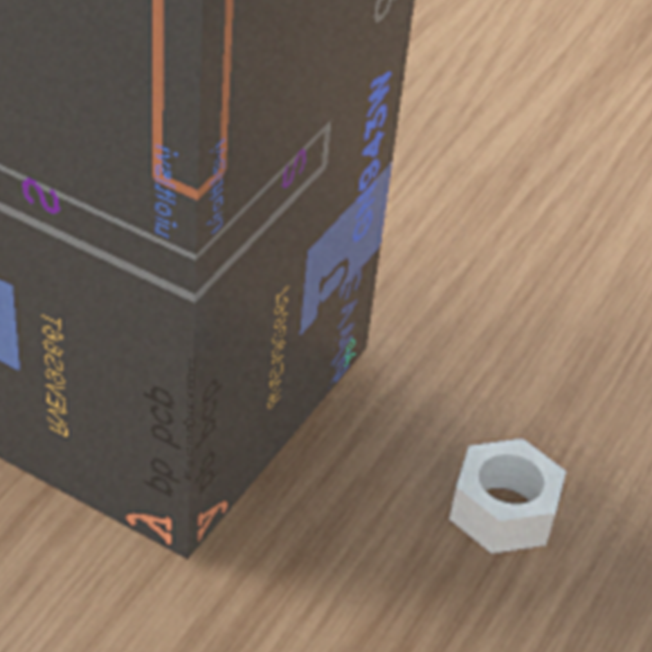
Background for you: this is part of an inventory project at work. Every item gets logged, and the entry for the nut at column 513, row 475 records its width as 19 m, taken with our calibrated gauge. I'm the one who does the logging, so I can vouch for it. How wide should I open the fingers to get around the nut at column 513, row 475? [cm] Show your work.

19 m can't be right, so I'll go by the picture.
Distance from the camera: about 31.6 cm
Endpoints: (457, 483), (555, 507)
Apparent span = sqrt((555 - 457)^2 + (507 - 483)^2) = 101 px
Focal length: about 1640 px
True span = distance from the camera * apparent span / focal length = 31.6 * 101 / 1640 = 1.9 cm
